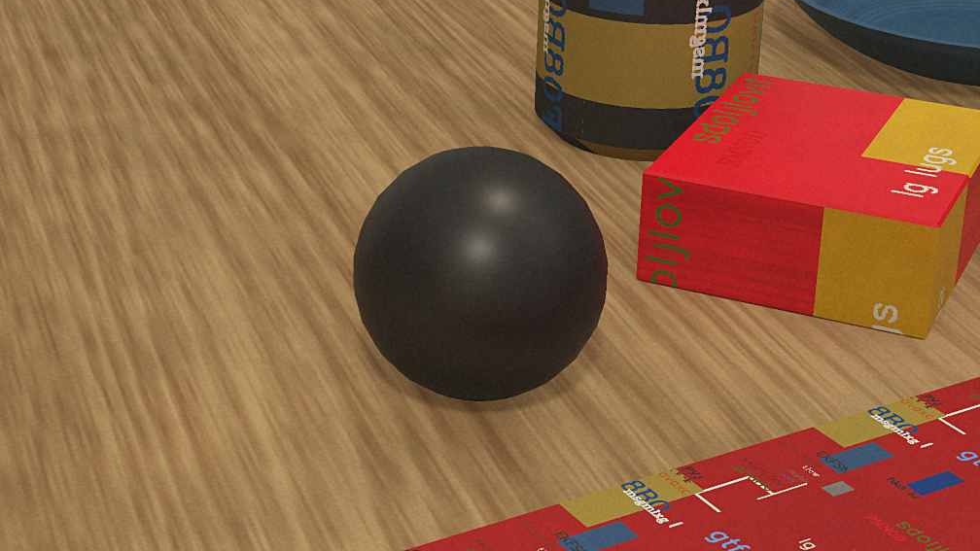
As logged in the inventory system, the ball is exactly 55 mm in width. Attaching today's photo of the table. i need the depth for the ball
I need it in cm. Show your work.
Real span = 5.5 cm (your figure)
Edge pixels: (390, 183), (570, 363)
Apparent span = sqrt((570 - 390)**2 + (363 - 183)**2) = 255 px
Focal length ~ 2030 px
Distance from the camera = focal length * real span / apparent span = 2030 * 5.5 / 255 = 43.8 cm
